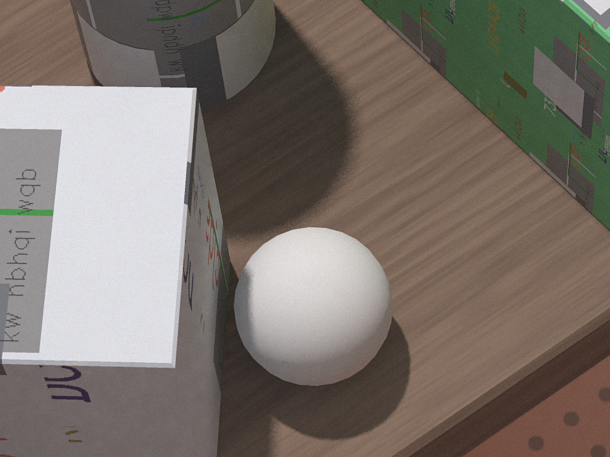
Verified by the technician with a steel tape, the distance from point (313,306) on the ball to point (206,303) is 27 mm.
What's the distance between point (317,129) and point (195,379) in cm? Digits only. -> 11.6
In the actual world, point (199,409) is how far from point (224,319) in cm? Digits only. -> 5.8
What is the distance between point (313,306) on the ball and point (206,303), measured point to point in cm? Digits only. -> 2.7
